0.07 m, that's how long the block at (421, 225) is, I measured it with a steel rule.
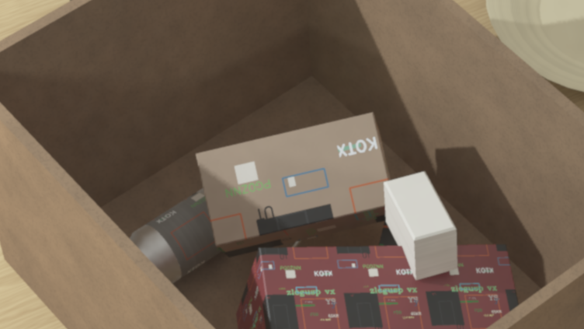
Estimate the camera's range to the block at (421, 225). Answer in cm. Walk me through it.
True size ≈ 7.0 cm (your figure)
Opposite edges: (397, 179), (444, 271)
Size in the image = √((444 - 397)² + (271 - 179)²) = 103 px
Focal length ≈ 2010 px
Distance from the camera = focal length · true size / size in the image = 2010 · 7.0 / 103 = 136.6 cm
